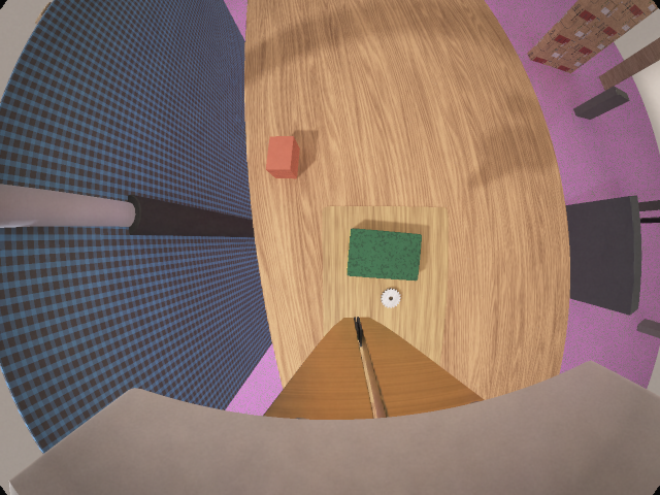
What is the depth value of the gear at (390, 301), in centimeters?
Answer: approximately 41.2 cm
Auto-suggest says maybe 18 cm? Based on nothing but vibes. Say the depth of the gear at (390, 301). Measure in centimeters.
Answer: approximately 41.2 cm
